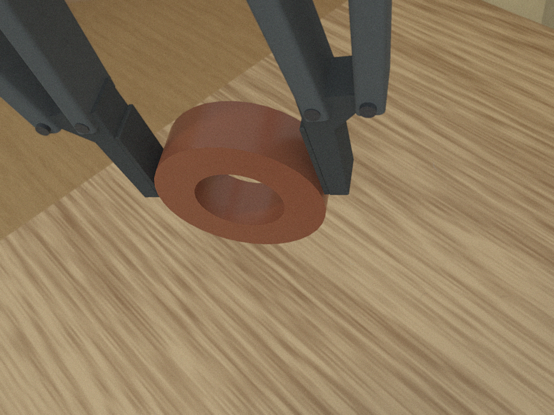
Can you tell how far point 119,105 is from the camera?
about 196 millimetres

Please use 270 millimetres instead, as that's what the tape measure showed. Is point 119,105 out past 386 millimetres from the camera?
no

